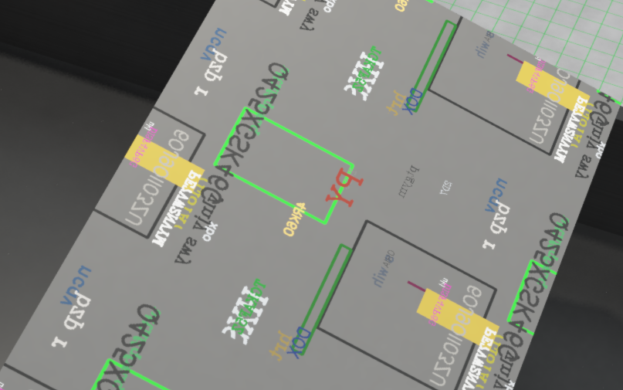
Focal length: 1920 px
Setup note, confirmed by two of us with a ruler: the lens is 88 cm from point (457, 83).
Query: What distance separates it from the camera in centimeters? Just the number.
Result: 88
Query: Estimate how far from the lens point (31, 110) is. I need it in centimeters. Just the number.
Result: 103.7
